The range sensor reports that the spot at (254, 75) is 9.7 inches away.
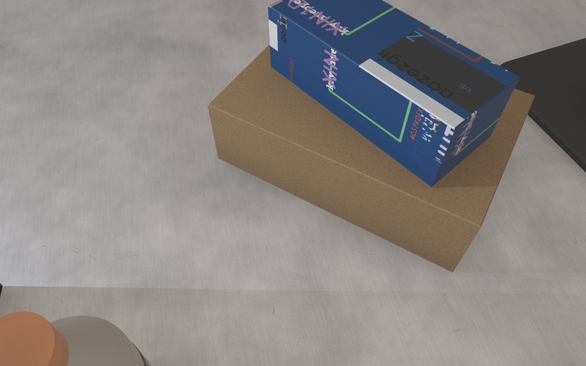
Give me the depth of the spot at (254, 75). 9.7 inches
